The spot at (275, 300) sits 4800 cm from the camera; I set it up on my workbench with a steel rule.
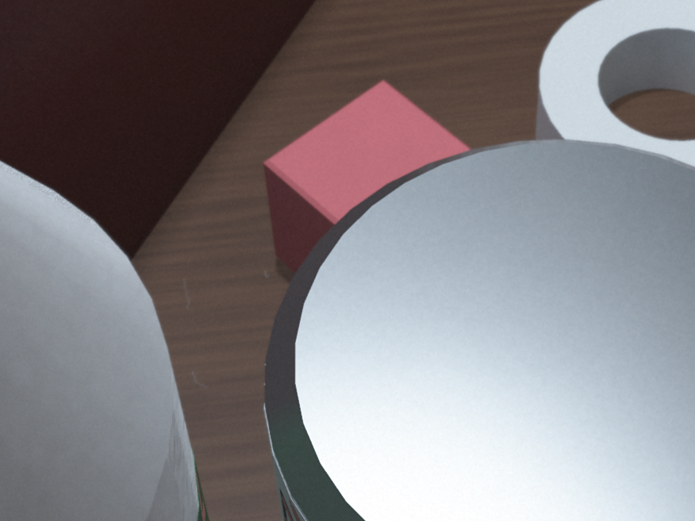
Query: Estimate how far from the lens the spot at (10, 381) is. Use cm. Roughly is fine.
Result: Approximately 14 cm
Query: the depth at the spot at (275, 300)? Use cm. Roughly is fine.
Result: 4800 cm can't be right. It looks like about 34 cm.
